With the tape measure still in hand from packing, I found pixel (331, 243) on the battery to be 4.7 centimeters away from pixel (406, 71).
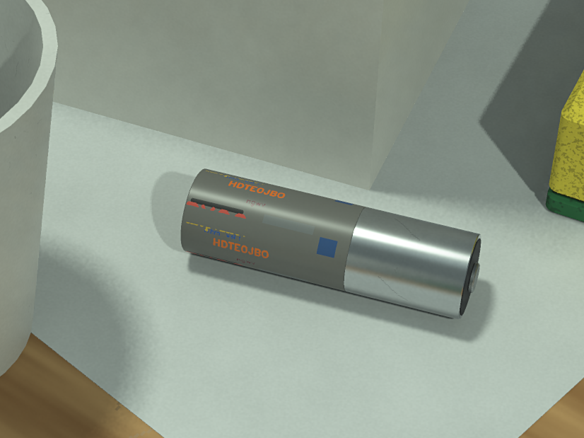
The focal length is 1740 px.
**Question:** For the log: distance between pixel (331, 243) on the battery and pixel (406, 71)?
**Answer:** It comes to 4.7 centimeters.

